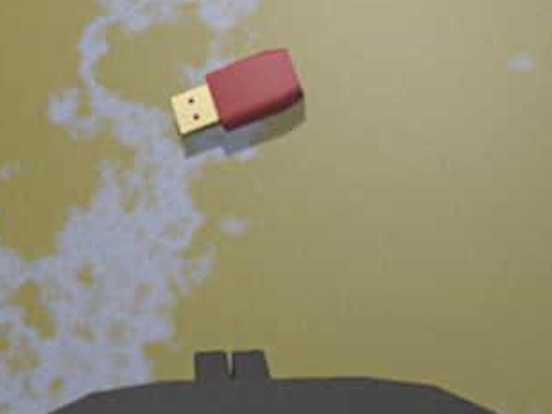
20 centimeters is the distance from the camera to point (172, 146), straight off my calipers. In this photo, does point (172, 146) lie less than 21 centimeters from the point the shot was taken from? yep
